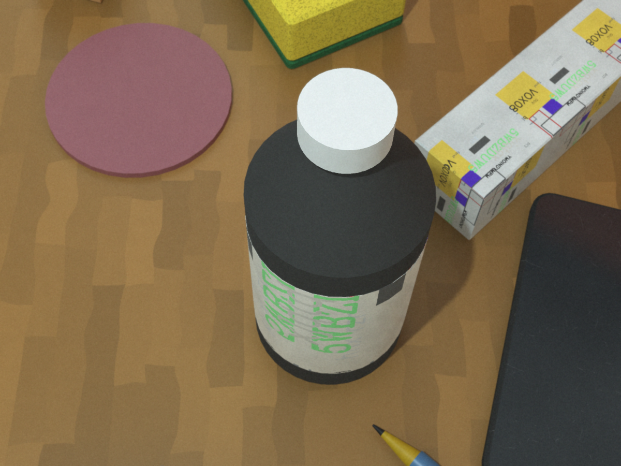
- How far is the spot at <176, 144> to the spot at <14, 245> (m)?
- ~0.091 metres.
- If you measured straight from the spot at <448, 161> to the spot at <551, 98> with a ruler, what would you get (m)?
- ~0.061 metres.
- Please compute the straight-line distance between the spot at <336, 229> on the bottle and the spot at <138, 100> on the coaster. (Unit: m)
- ~0.206 metres.
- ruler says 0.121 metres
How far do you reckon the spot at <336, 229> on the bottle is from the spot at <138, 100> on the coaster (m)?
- 0.121 metres.
